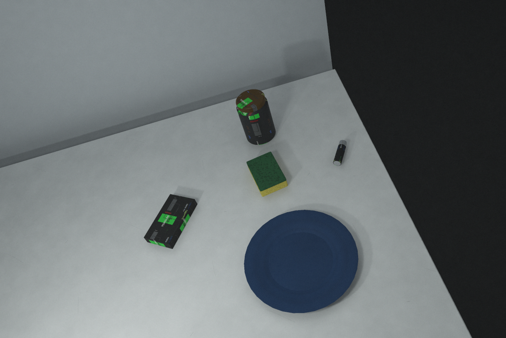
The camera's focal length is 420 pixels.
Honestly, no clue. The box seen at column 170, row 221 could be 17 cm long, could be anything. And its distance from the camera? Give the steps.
True size ≈ 12.6 cm
Edge pixels: (157, 244), (183, 196)
Size in the image = √((183 - 157)² + (244 - 196)²) = 55 px
Distance = focal length × true size / size in the image = 420 × 12.6 / 55 = 96.2 cm
